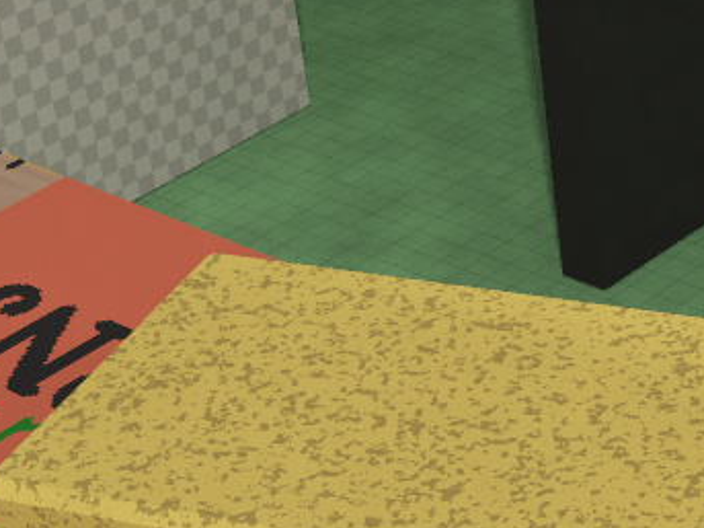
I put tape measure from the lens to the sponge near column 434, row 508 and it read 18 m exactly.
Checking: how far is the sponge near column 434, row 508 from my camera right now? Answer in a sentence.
It looks closer to 0.36 m, so I'd double-check that 18 m.

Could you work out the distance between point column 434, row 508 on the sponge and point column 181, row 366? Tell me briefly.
Close to 0.056 m.

